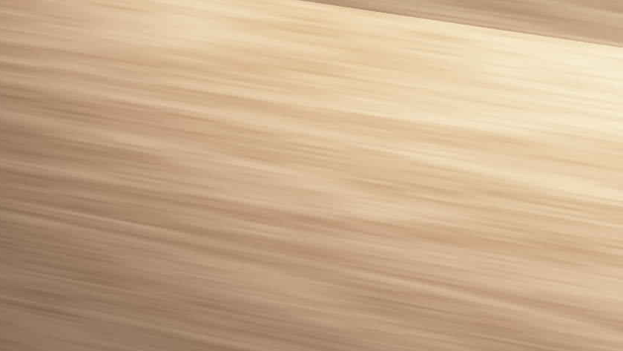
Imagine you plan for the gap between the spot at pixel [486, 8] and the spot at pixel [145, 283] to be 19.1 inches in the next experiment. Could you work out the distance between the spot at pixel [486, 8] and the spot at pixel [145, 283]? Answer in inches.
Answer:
As the crow flies, the spot at pixel [486, 8] to the spot at pixel [145, 283] is 4.7 inches.
